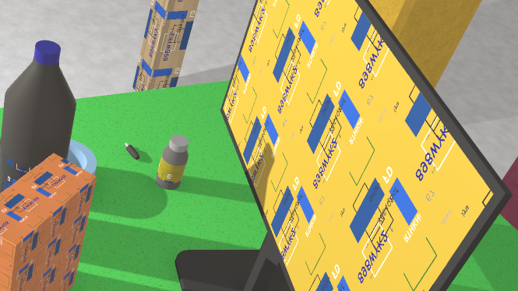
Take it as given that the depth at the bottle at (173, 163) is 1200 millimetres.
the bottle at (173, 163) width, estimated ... 40 millimetres.
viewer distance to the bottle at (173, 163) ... 1200 millimetres.
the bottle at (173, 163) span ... 94 millimetres.
